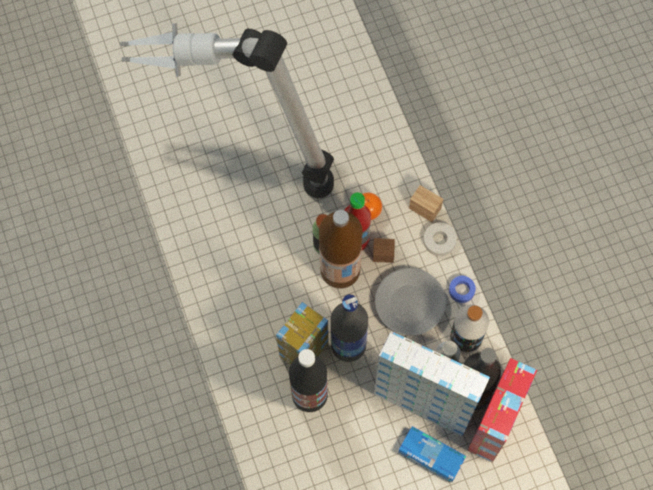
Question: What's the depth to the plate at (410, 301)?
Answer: 2.7 m

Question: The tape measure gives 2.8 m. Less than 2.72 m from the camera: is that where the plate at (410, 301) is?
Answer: no

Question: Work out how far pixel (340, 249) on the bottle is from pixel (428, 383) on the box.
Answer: 0.34 m

